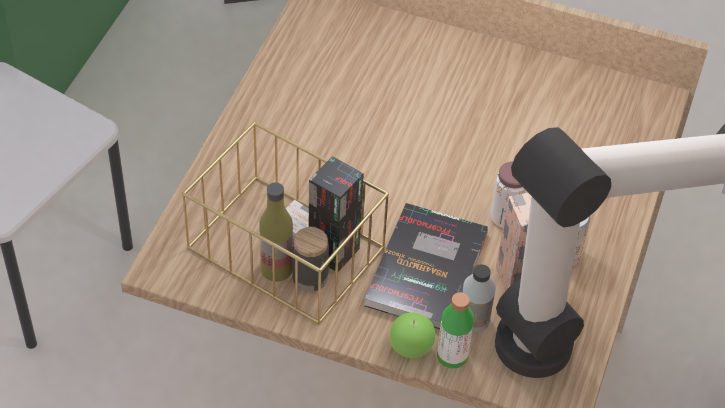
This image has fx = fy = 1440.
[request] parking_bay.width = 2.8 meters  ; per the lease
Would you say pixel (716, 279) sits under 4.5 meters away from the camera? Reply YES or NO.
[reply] YES.
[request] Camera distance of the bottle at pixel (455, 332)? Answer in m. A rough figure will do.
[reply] About 2.5 meters.
